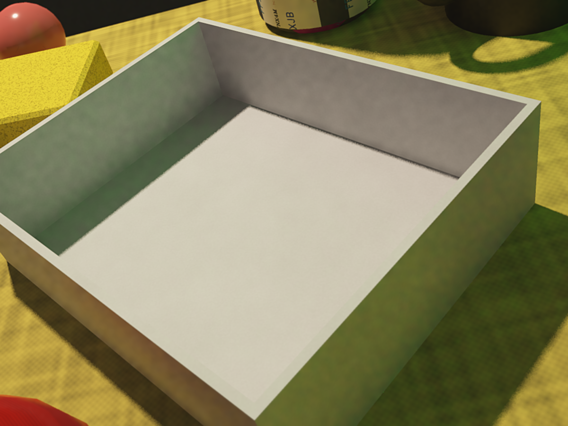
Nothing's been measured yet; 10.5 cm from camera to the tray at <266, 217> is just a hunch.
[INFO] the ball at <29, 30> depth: 37.1 cm
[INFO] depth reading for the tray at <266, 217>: 25.4 cm
